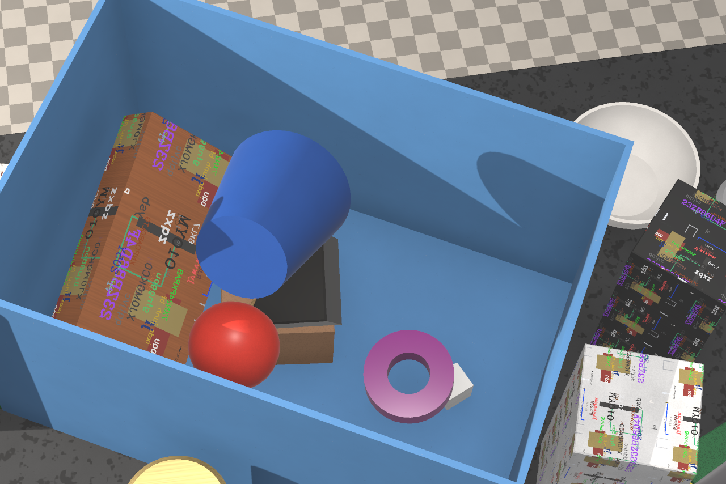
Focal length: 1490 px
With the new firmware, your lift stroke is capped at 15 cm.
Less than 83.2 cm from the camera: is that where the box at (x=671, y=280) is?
no
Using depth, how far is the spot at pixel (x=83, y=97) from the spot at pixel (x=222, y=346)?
Roughly 21.2 cm.
